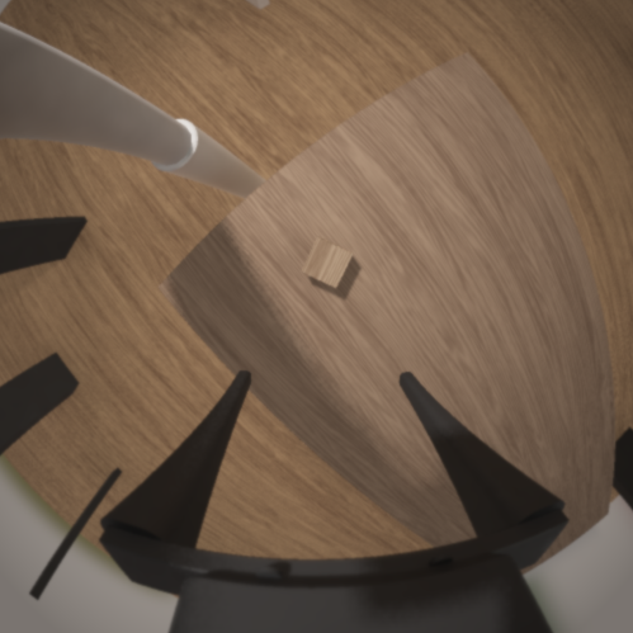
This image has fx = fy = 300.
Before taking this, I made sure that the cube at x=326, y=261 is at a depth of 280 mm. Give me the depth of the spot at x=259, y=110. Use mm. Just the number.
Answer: 741
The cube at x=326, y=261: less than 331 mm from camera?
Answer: Yes.
